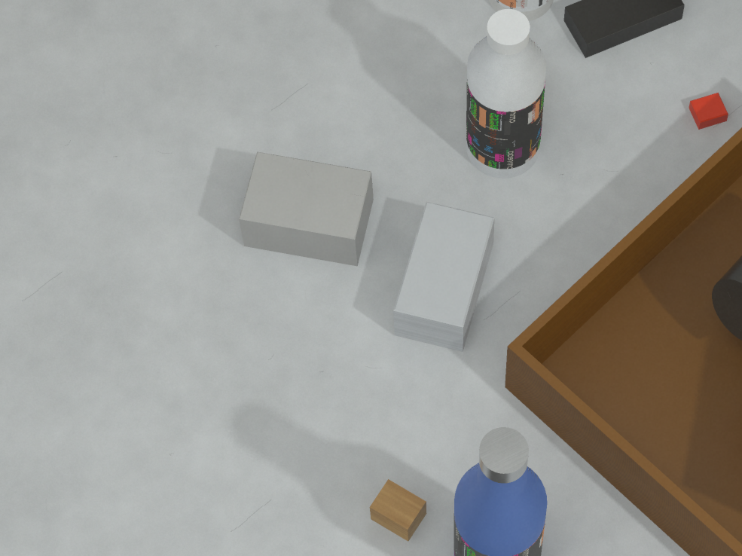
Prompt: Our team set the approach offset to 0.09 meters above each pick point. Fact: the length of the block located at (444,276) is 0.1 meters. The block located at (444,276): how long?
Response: 0.1 meters

